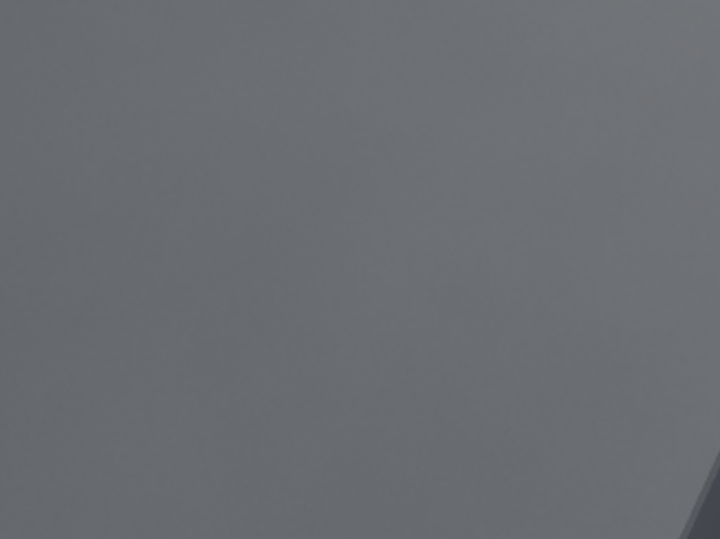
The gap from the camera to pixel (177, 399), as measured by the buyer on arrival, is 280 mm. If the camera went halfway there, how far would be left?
140 mm.
